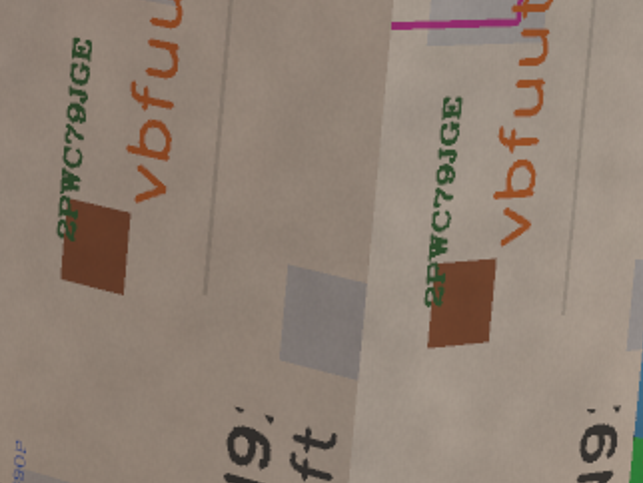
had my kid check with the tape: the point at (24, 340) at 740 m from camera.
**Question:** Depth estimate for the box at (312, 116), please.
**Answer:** 696 mm

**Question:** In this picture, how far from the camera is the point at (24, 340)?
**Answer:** It looks closer to 740 mm, so I'd double-check that 740 m.

